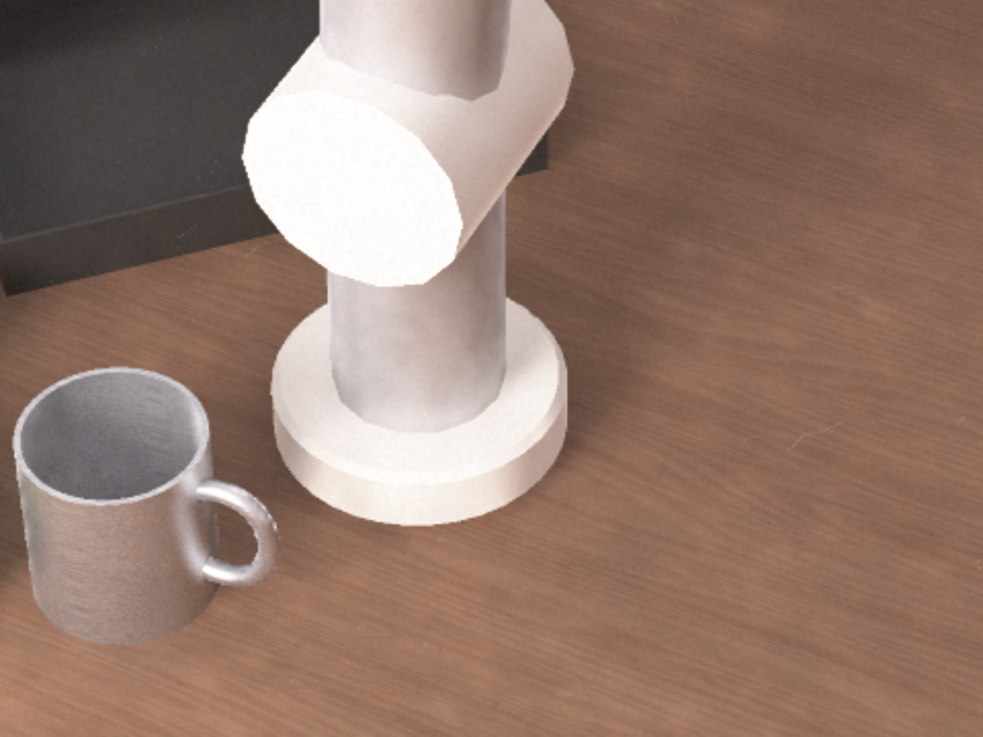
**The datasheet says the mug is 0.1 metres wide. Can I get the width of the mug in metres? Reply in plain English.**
0.1 metres

